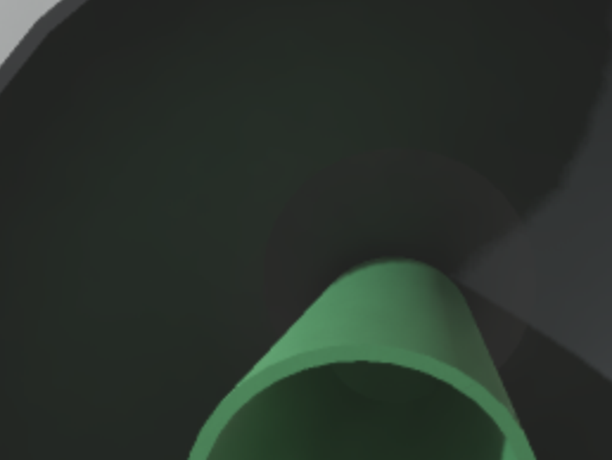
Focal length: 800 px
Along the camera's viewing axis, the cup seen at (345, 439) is 212 millimetres out.
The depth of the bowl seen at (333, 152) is 222 millimetres.
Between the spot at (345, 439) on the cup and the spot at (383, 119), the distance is 86 millimetres.
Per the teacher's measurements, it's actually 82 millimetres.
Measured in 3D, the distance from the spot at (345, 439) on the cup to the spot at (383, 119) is 82 millimetres.
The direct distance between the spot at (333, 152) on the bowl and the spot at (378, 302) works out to 62 millimetres.
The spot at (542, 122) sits 194 millimetres from the camera.
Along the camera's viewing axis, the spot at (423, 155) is 209 millimetres out.
